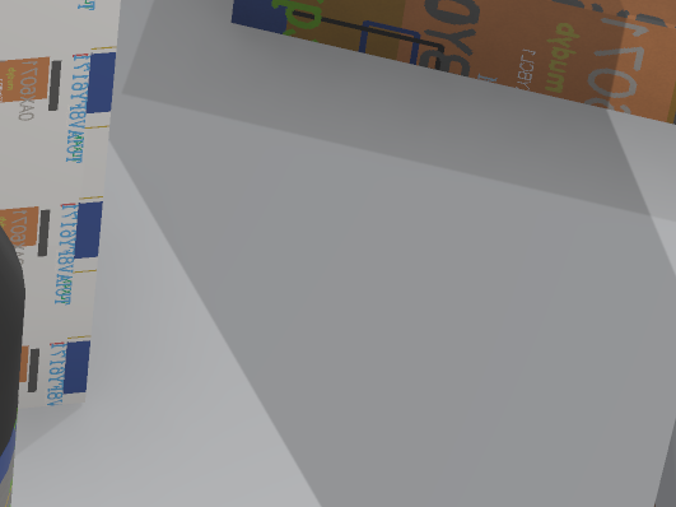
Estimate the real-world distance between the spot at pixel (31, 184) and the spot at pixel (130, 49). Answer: That's roughly 16.3 centimeters.
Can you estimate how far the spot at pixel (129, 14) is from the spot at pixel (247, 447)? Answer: It's about 15.7 centimeters.
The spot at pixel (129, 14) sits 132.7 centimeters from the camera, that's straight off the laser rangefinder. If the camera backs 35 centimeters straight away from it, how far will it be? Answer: Going by the figure you gave, it's 167.7 centimeters.
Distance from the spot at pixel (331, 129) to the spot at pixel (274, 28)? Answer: Straight line: 3.9 centimeters.
